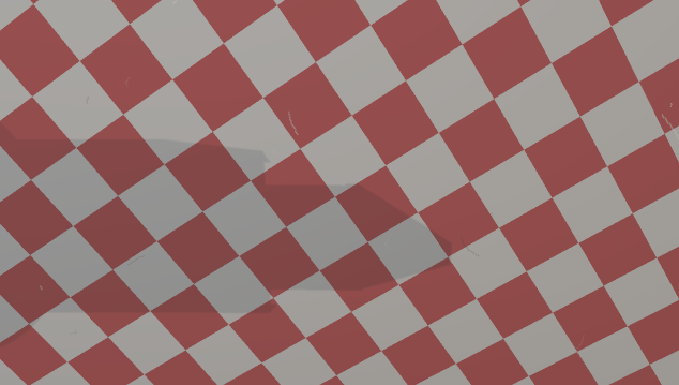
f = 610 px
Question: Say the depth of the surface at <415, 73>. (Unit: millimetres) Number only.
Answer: 136

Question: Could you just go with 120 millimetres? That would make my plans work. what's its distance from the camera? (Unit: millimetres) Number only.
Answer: 136

